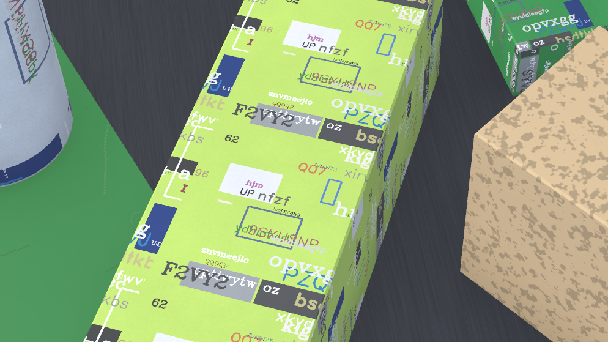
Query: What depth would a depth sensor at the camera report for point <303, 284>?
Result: It's roughly 44.3 cm from the lens.
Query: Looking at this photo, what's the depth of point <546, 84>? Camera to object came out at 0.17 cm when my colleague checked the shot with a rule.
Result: It looks closer to 46.9 cm, so I'd double-check that 0.17 cm.
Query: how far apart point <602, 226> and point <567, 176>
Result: That's roughly 2.1 cm.
